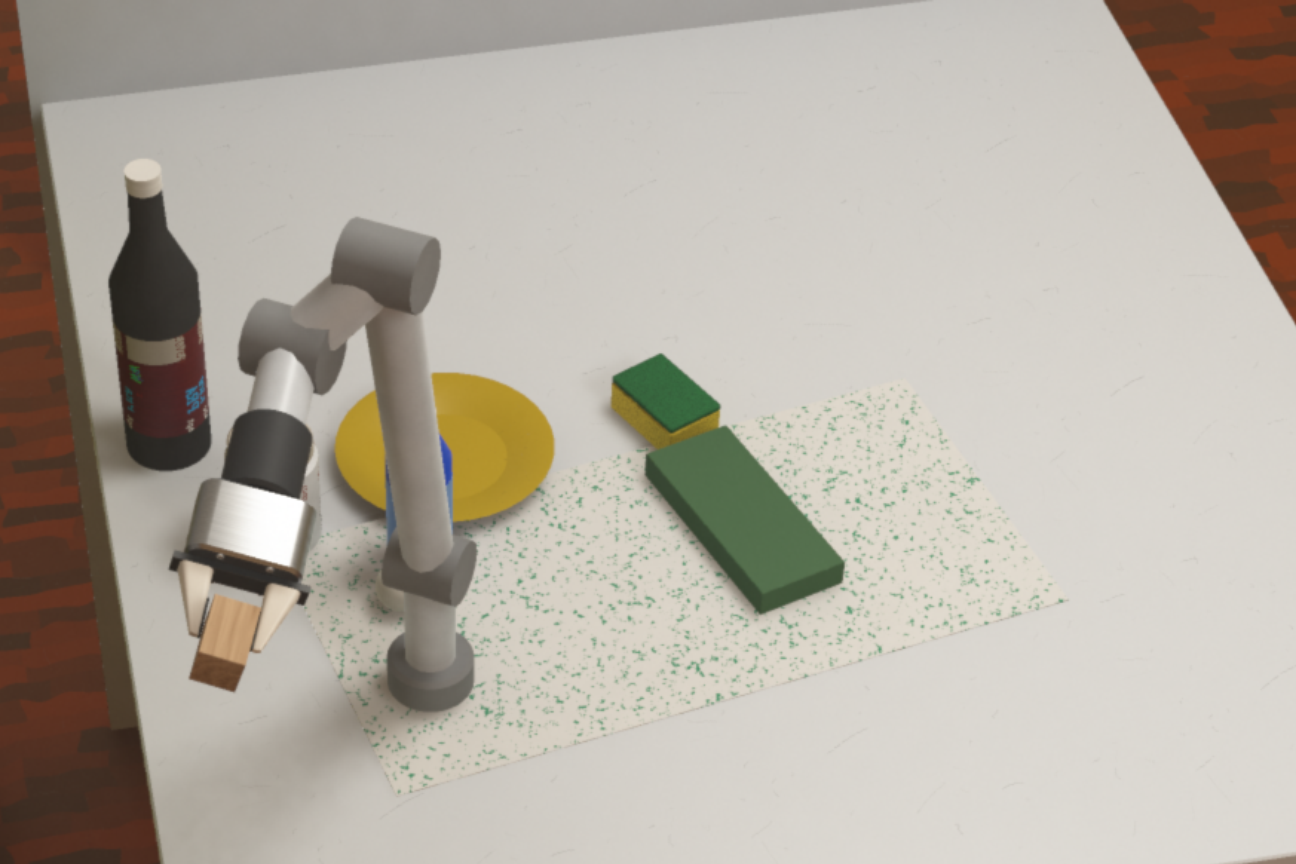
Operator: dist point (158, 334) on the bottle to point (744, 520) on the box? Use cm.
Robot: 52 centimetres
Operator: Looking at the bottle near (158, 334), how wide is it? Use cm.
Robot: 8 centimetres
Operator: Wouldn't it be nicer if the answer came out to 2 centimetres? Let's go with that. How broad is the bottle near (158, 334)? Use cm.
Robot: 8 centimetres
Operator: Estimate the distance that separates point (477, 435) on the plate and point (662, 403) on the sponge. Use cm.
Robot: 17 centimetres
